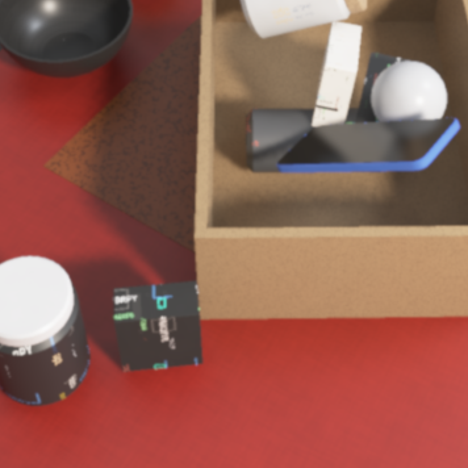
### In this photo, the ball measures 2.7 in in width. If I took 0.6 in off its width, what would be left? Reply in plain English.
Going by the figure you gave, it's 2.1 in.

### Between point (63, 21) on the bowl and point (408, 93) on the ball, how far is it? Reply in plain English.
The straight-line distance between point (408, 93) on the ball and point (63, 21) on the bowl is 18.5 in.

